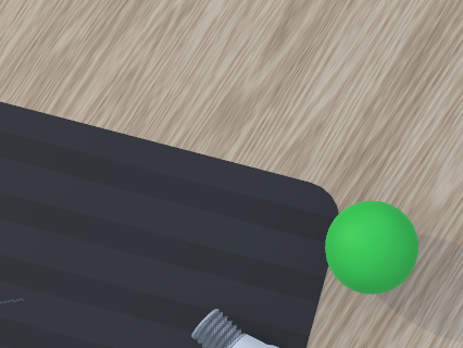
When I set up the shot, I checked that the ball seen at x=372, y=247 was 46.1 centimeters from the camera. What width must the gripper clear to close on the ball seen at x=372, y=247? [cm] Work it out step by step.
Depth ≈ 46.1 cm (from the question)
Edges: (325, 247), (417, 247)
Size in pixels = 417 - 325 = 92 px
Focal length ≈ 1490 px
True size = depth · size in pixels / focal length = 46.1 · 92 / 1490 = 2.8 cm
